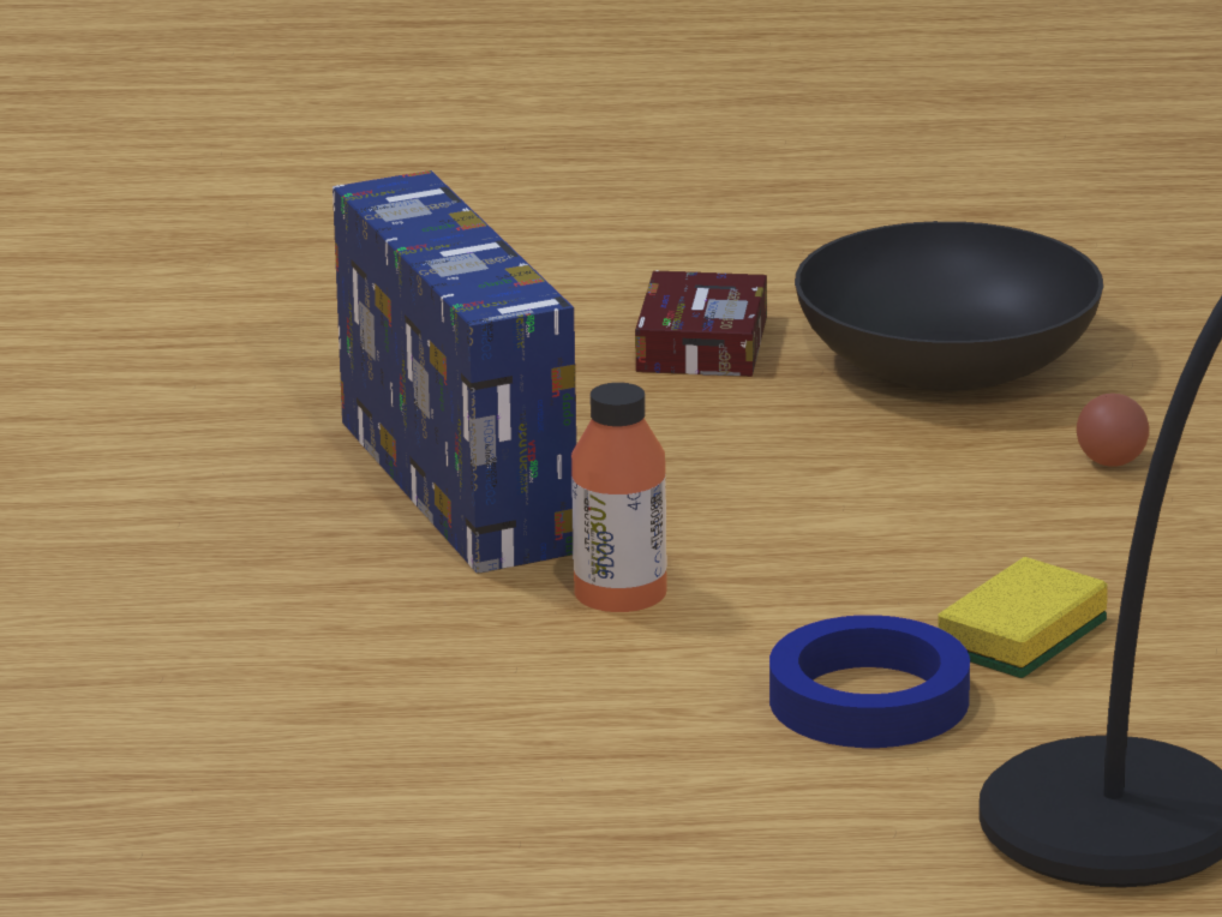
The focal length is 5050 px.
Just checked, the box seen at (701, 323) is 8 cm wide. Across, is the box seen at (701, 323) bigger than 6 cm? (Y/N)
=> Y.
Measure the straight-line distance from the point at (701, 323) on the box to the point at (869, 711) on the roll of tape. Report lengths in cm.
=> 51
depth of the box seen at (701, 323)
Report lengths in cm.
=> 319
